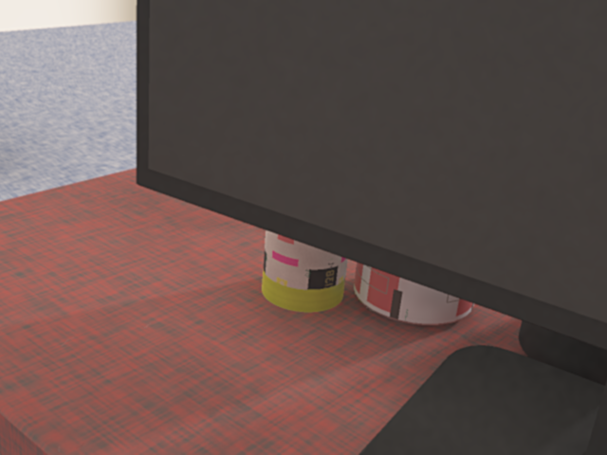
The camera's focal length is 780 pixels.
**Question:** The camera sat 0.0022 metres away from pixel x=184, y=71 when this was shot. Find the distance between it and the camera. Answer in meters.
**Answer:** I think there's been a mix-up: it looks like 0.37 metres, not 0.0022 metres.

